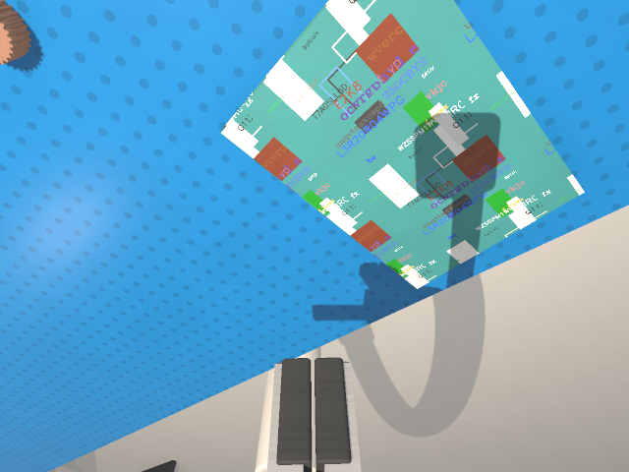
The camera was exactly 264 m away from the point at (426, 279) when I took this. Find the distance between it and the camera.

It looks closer to 264 millimetres, so I'd double-check that 264 m.

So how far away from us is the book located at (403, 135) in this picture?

Its depth is about 194 millimetres.

